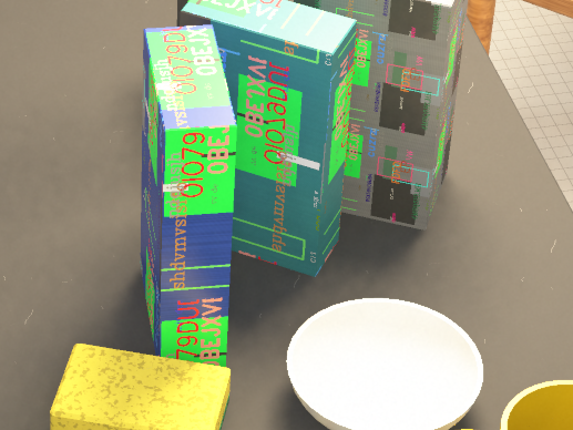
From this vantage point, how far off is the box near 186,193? 122 centimeters
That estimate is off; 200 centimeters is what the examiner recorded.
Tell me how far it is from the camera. 200 centimeters
